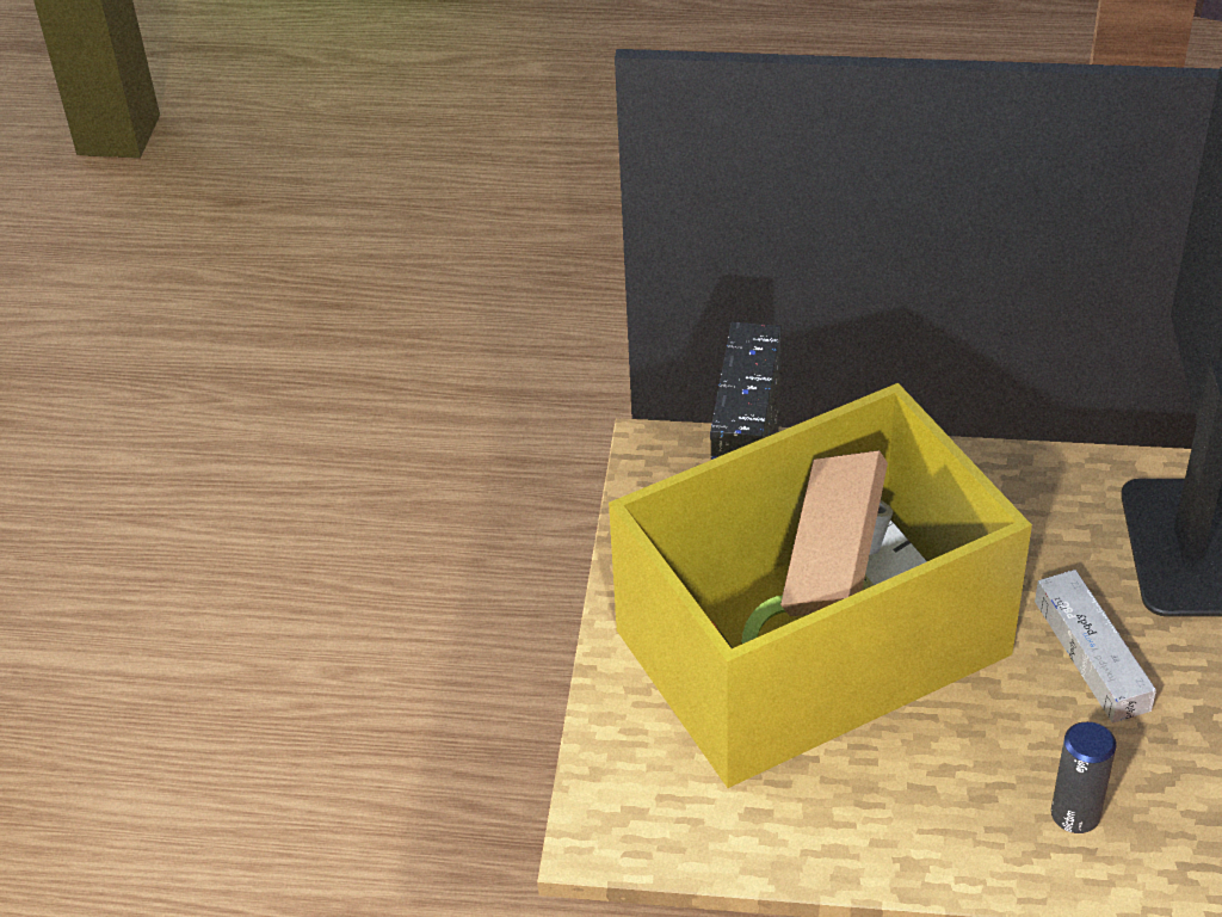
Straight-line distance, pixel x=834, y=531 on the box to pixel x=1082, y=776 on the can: 0.37 m.
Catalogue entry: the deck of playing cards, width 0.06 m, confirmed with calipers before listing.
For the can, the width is 0.05 m.
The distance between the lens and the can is 2.13 m.
